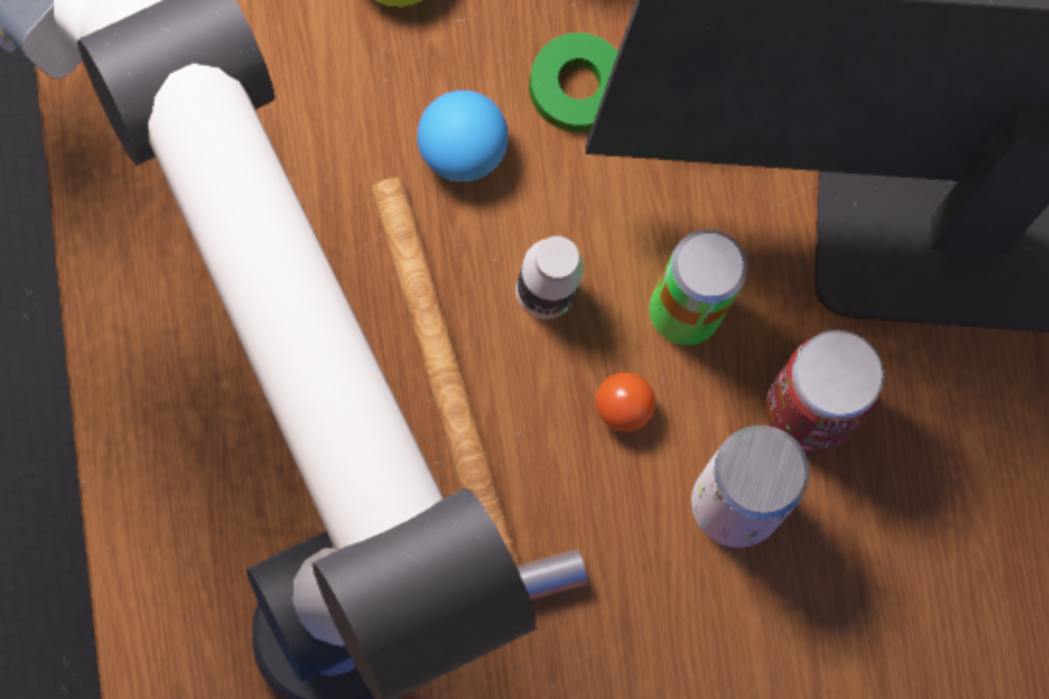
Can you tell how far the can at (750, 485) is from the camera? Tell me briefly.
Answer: I'd estimate 2.24 metres.
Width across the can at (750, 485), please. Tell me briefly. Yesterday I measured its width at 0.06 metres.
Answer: 0.06 metres wide.
